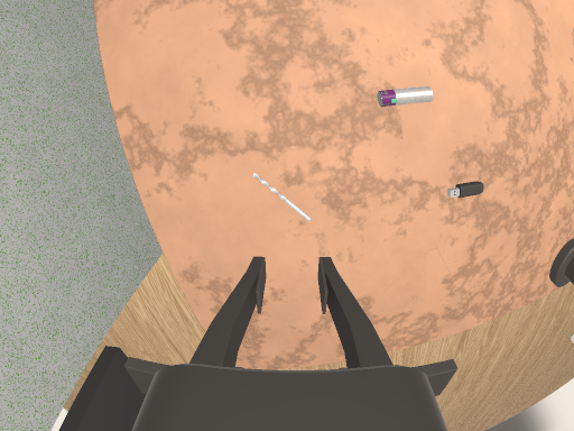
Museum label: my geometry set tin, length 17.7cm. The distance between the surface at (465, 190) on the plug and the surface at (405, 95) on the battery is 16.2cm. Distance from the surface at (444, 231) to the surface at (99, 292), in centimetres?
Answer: 96.7
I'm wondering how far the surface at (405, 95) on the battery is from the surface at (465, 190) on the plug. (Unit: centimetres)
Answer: 16.2
